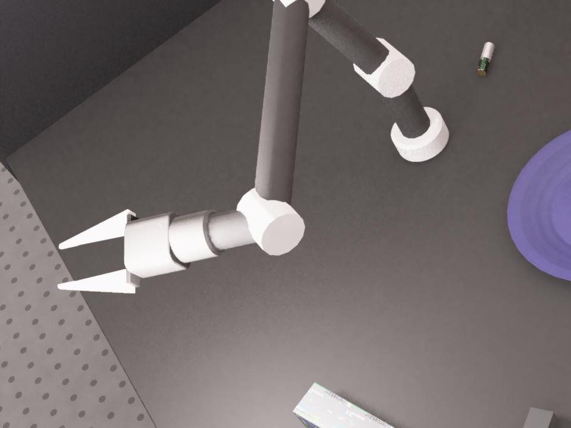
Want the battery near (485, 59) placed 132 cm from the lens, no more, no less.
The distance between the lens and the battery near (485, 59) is 192 cm.
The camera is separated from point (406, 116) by 182 cm.
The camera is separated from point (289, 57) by 160 cm.
